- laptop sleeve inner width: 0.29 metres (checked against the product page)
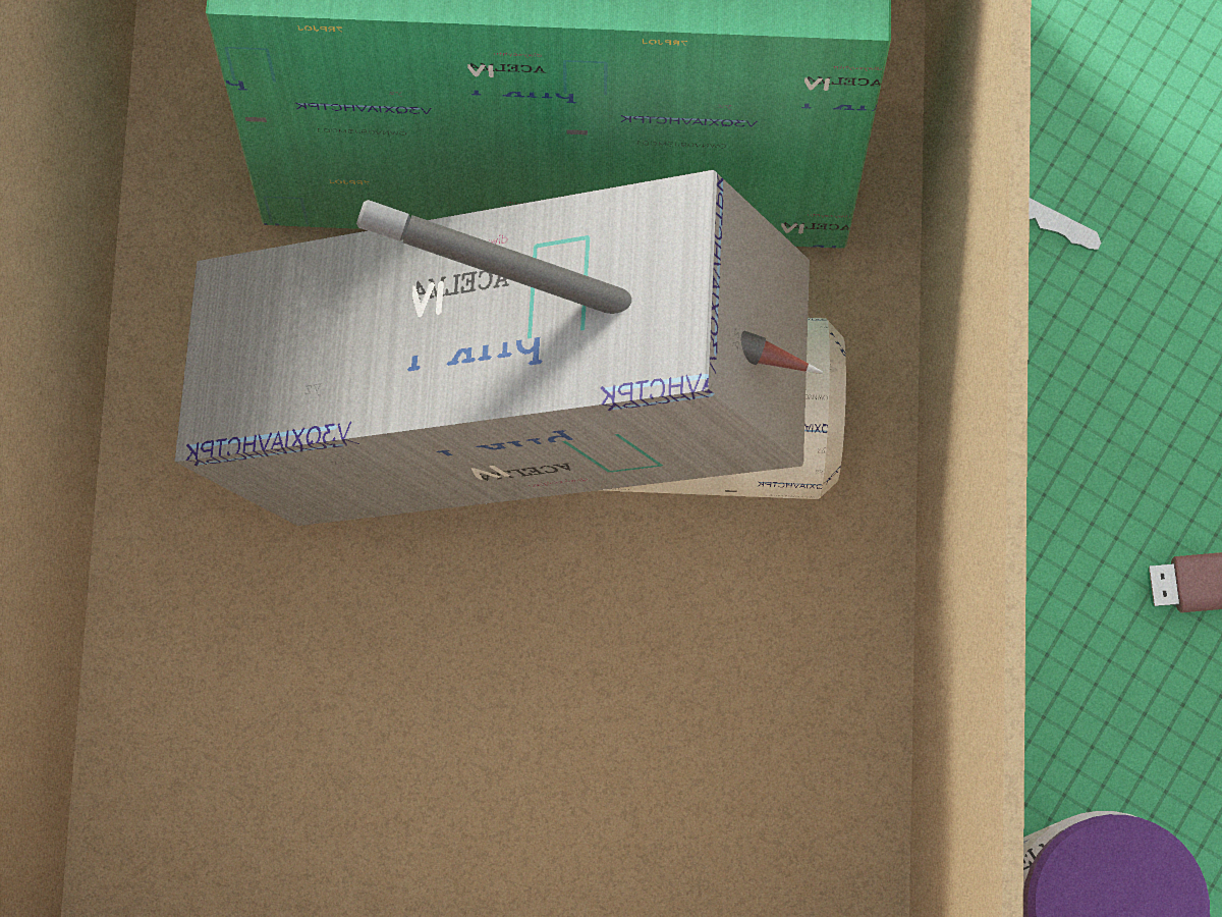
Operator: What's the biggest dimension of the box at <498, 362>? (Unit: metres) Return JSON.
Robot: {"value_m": 0.202}
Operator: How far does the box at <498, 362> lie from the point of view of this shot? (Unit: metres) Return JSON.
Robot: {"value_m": 0.8}
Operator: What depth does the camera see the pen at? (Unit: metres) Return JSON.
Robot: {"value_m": 0.781}
